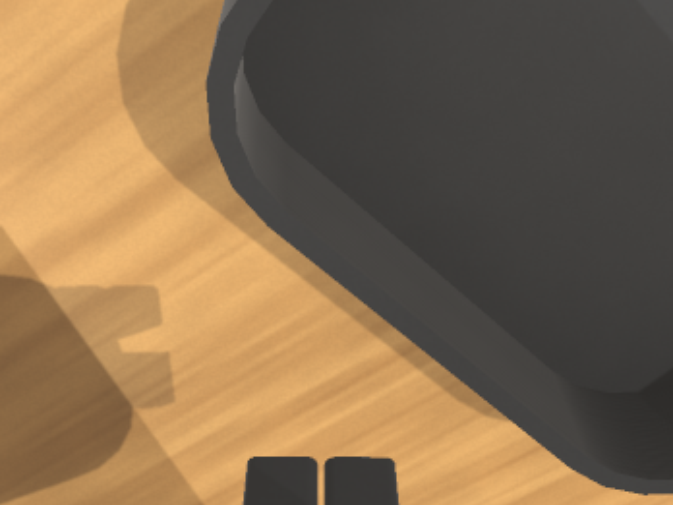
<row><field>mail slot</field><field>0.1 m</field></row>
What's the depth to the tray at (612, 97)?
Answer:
~0.167 m
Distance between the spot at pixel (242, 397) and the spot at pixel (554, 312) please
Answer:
~0.073 m
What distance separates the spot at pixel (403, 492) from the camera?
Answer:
~0.224 m
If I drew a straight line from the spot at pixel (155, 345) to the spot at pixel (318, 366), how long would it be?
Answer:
~0.037 m
